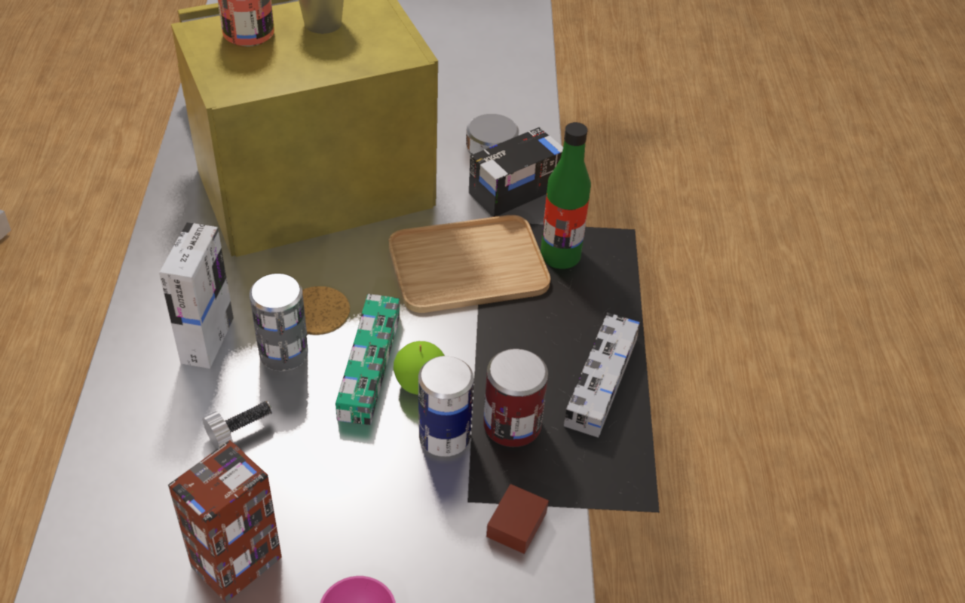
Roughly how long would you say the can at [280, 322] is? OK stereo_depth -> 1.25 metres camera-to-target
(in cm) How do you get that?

Depth = 125.0 cm (your figure)
Edges: (273, 274), (284, 370)
Apparent span = √((284 - 273)² + (370 - 274)²) = 97 px
Focal length ≈ 1120 px
Physical span = depth × apparent span / focal length = 125.0 × 97 / 1120 = 10.8 cm
